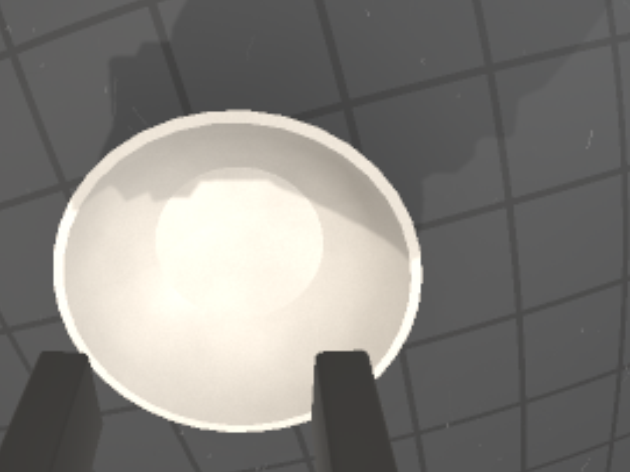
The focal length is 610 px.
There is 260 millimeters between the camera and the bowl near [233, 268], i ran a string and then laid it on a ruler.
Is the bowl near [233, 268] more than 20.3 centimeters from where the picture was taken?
Yes.
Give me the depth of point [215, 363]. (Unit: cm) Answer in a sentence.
That's 26.4 centimeters.
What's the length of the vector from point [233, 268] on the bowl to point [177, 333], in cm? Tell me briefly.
3.9 centimeters
